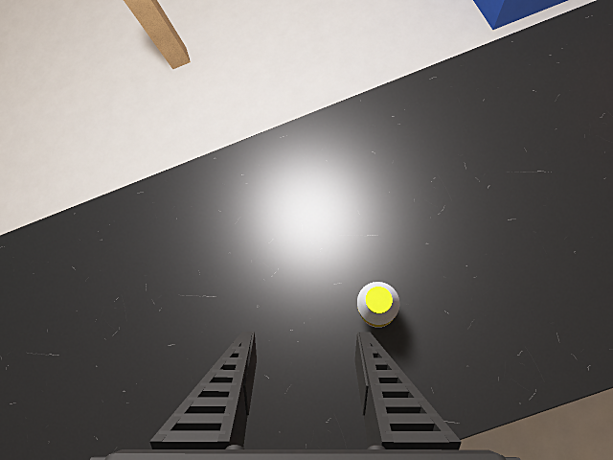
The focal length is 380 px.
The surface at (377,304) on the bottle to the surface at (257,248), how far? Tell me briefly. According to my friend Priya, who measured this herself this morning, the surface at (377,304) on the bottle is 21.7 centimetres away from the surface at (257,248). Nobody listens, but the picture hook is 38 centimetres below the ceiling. I get 21.7 centimetres.
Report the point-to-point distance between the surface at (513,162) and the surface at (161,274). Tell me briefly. Straight line: 52.9 centimetres.
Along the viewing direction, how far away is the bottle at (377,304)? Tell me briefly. The camera is 40.6 centimetres from the bottle at (377,304).
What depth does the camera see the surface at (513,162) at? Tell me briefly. That's 53.3 centimetres.
